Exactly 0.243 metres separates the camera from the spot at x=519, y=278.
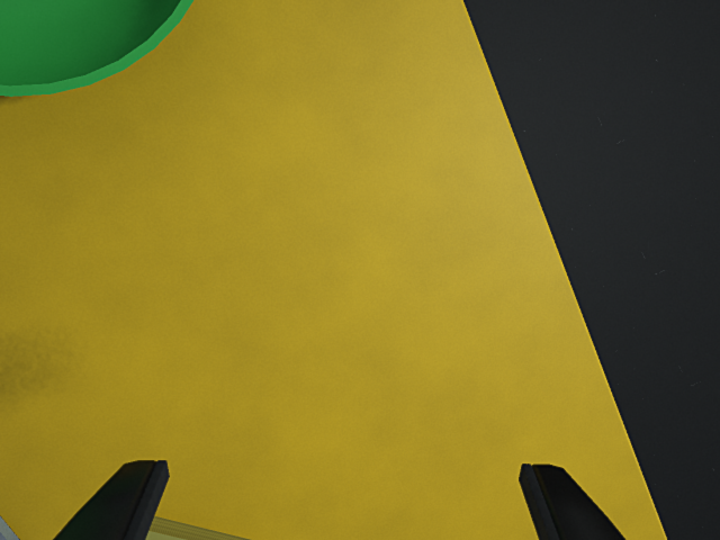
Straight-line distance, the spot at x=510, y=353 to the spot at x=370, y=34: 0.15 metres.
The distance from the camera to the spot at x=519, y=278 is 0.243 metres.
